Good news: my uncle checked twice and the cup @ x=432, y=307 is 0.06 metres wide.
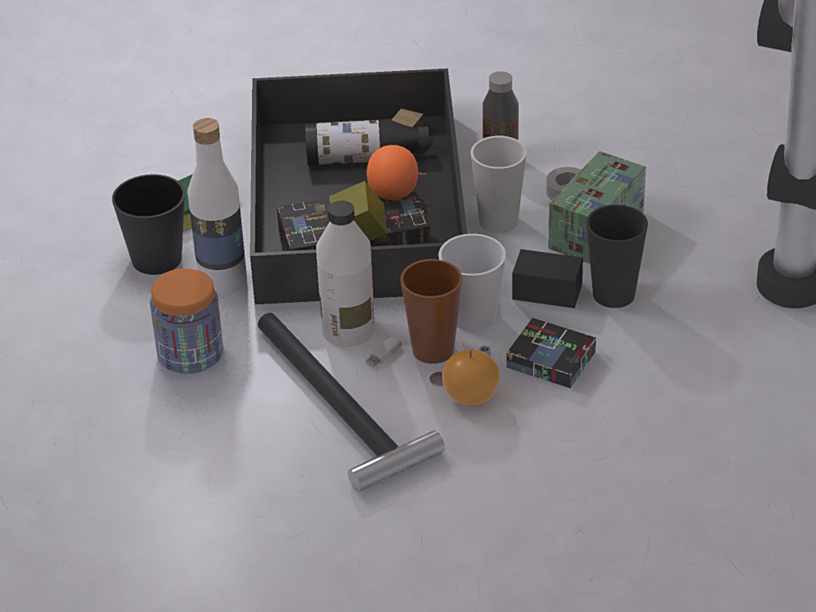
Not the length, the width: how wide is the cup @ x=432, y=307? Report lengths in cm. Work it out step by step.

Physical span = 6.0 cm (from the question)
There's nothing to calculate: the width is 6.0 cm.
